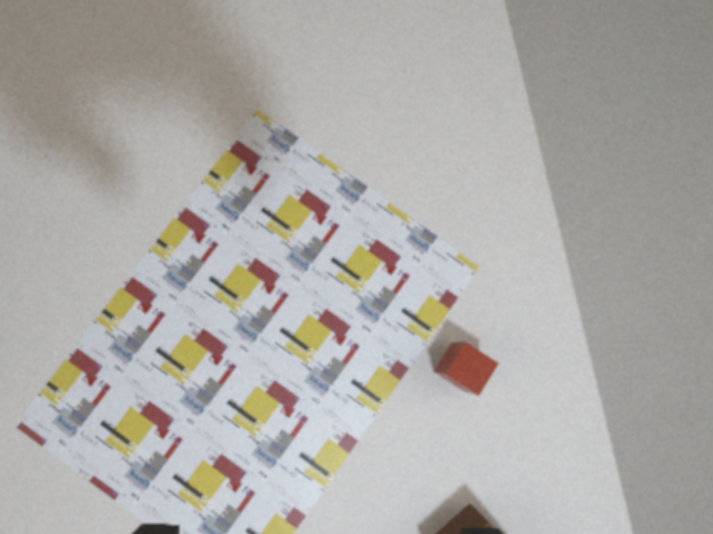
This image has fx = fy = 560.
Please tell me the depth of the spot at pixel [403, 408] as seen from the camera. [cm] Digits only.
41.2
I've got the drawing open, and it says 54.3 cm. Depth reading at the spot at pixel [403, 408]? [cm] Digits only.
54.3
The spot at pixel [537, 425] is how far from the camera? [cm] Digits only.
55.2
